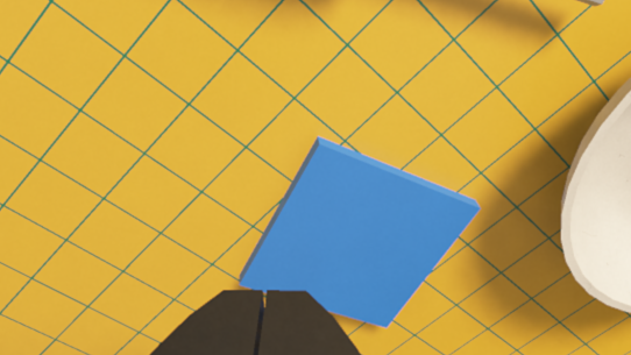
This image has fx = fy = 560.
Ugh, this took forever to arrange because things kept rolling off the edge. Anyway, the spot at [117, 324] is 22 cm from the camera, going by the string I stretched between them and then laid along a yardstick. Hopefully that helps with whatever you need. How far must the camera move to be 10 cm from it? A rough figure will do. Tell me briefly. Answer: That would be 12 cm.
